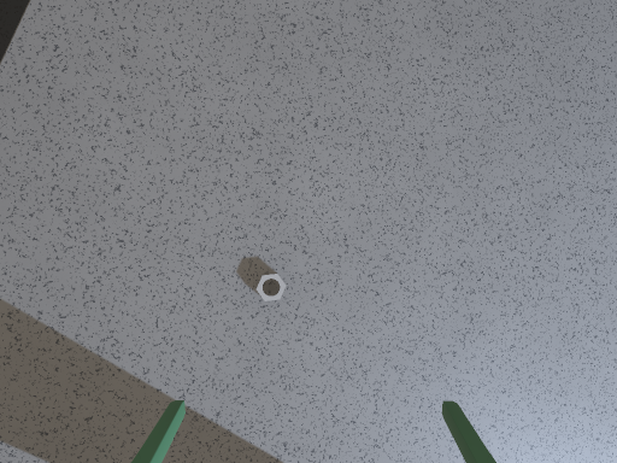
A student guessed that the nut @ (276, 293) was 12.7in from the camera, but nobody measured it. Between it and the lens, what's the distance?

10.5in

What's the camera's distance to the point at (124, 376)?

10.1in

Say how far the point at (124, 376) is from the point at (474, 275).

11.2in

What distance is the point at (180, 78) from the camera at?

10.3in

